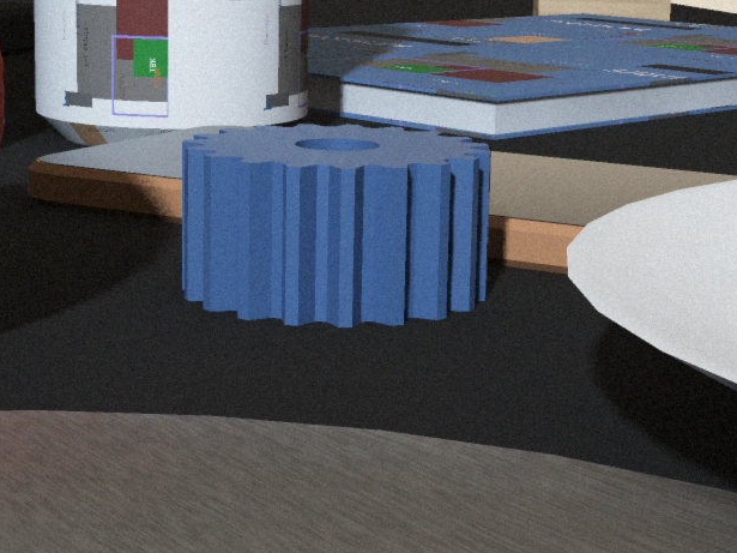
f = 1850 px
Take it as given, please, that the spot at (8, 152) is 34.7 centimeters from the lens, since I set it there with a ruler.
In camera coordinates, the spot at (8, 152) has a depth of 34.7 centimeters.
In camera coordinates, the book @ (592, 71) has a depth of 43.3 centimeters.
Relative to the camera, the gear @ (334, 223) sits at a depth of 21.8 centimeters.
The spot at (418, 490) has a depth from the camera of 12.8 centimeters.
